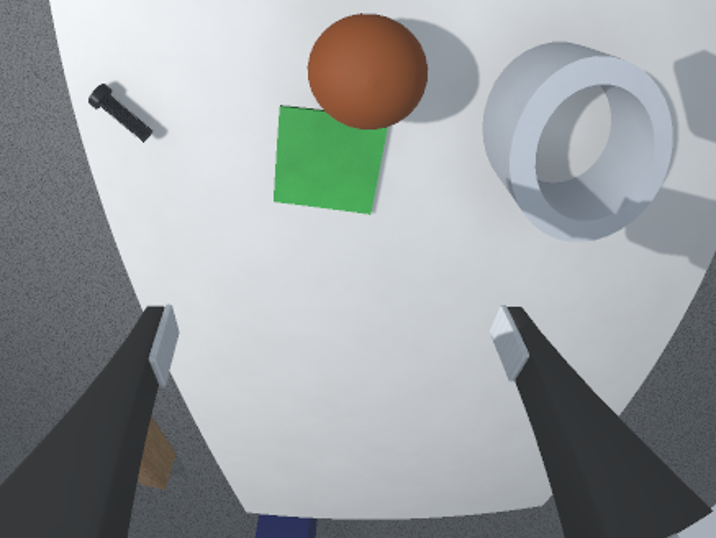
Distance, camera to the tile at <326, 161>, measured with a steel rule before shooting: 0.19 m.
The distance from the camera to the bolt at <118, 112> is 0.16 m.
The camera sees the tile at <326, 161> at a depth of 0.19 m.
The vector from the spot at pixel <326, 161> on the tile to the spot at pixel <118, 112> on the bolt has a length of 0.1 m.
